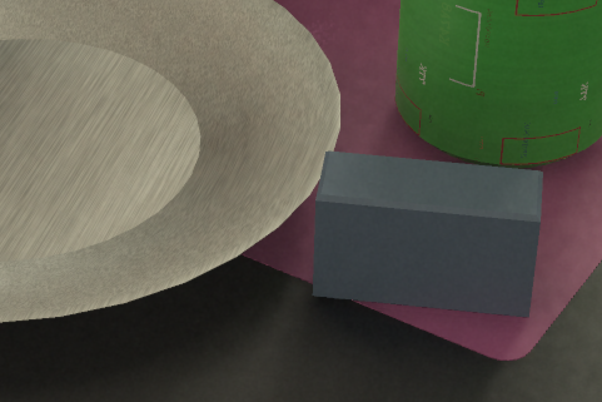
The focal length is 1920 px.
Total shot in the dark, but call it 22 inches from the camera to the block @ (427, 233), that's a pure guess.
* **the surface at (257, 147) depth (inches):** 25.9
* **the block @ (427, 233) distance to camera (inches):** 23.3
